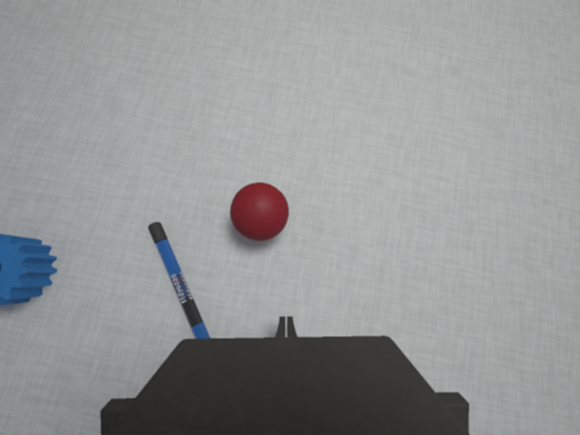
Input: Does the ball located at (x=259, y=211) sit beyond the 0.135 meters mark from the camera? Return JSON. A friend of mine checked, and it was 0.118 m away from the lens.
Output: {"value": false}
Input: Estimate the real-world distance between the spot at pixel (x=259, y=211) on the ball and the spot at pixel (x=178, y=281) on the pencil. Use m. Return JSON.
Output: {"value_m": 0.054}
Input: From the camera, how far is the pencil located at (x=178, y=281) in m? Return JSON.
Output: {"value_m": 0.132}
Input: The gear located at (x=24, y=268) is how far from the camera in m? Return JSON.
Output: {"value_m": 0.12}
